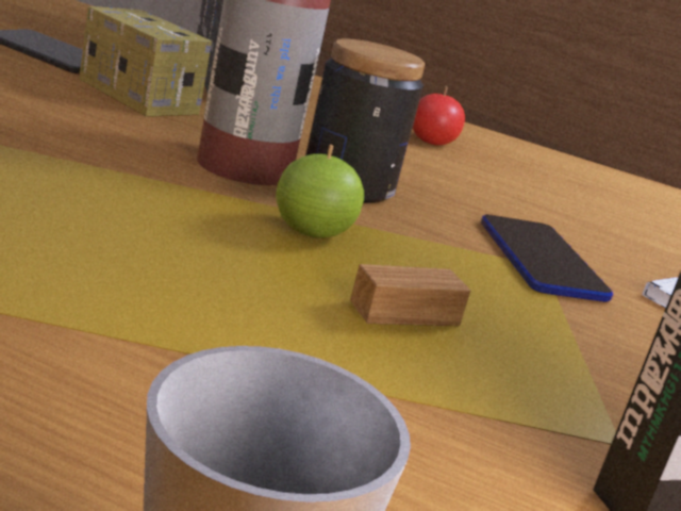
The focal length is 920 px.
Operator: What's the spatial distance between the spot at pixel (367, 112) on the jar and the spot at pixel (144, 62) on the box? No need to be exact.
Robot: 0.26 meters
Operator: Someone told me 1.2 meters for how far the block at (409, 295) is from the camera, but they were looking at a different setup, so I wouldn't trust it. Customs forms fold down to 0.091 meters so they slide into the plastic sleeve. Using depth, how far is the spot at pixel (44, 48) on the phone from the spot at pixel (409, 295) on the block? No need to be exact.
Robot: 0.63 meters
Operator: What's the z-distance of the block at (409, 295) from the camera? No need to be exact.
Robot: 0.6 meters
